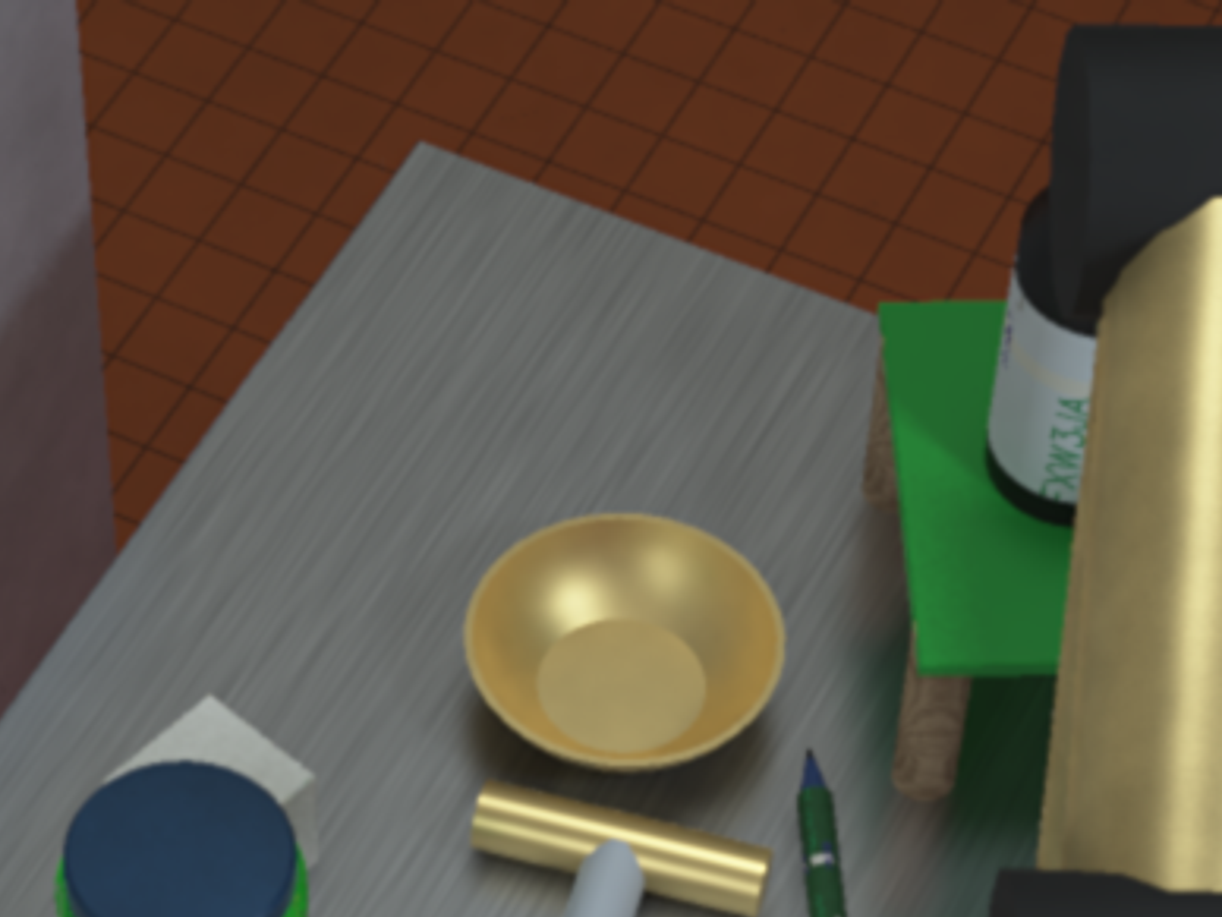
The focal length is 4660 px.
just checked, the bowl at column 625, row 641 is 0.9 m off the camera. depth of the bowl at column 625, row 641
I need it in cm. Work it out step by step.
Depth = 90.0 cm (given)
Answer: 90.0 cm
